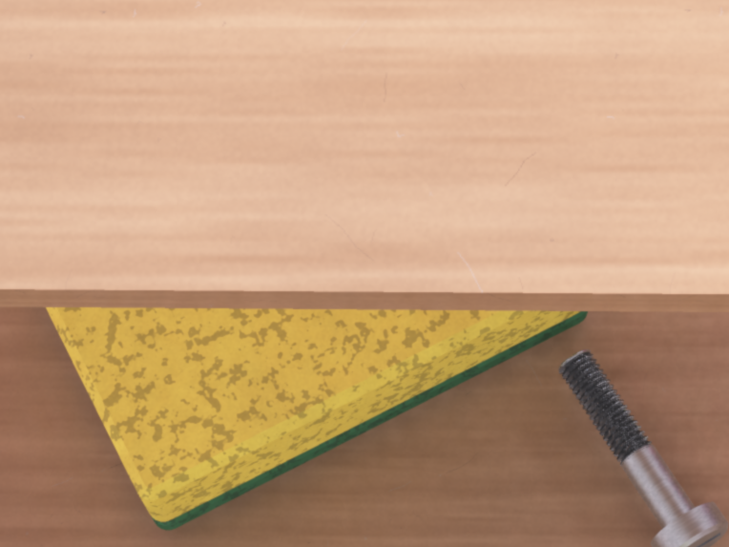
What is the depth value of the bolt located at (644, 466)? The depth of the bolt located at (644, 466) is 581mm.
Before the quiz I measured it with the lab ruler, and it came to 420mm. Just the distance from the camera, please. Seen from the camera, the bolt located at (644, 466) lies at a depth of 420mm.
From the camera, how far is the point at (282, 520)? The point at (282, 520) is at a depth of 430mm.
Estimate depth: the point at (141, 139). The z-distance from the camera to the point at (141, 139) is 249mm.
